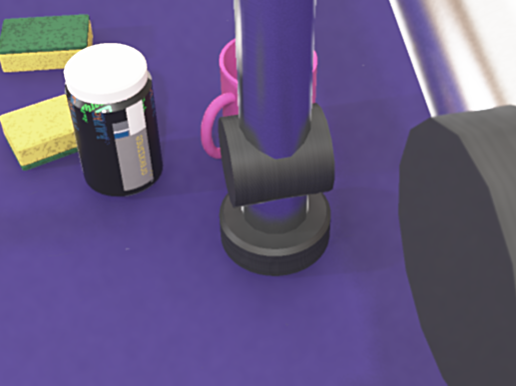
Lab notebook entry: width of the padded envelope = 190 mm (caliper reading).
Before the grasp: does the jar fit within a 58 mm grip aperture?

no

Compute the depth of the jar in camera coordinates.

approximately 710 mm

